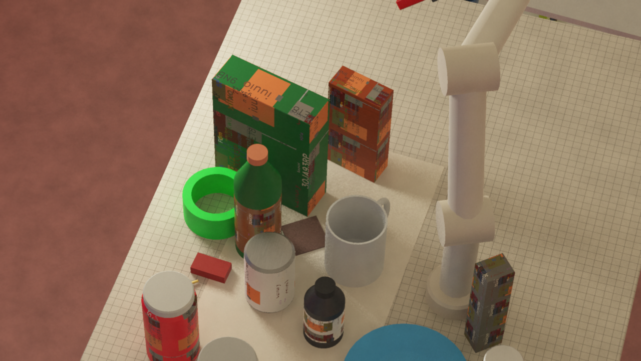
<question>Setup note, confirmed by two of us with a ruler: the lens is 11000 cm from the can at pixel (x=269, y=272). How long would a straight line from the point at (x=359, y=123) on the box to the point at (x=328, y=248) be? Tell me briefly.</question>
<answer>Approximately 20 cm.</answer>
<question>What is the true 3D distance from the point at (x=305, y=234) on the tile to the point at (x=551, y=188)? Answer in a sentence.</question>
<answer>That's roughly 40 cm.</answer>
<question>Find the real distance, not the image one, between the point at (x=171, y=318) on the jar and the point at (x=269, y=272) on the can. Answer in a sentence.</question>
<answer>It's about 17 cm.</answer>
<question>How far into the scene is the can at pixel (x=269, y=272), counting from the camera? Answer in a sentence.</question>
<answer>Roughly 253 cm. The 11000 cm figure must have the wrong number or unit.</answer>
